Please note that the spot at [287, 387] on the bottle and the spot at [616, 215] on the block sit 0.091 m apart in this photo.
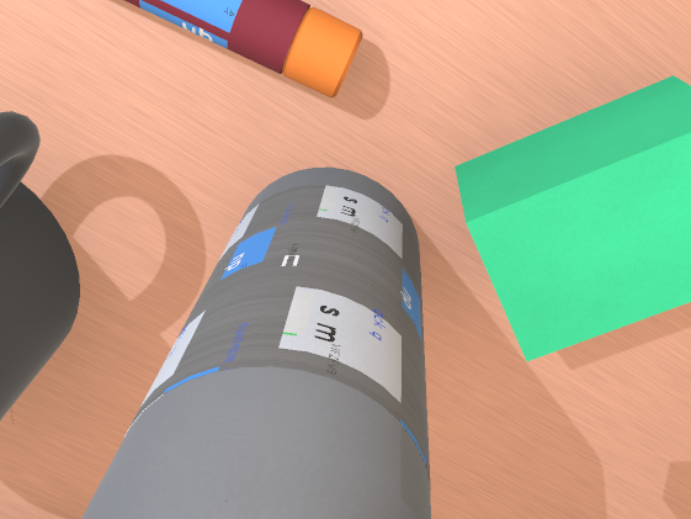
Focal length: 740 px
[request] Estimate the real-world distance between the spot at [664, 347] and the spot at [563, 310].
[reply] roughly 0.07 m
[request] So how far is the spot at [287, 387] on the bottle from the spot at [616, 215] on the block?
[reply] 0.091 m
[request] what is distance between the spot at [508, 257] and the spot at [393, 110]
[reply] roughly 0.055 m
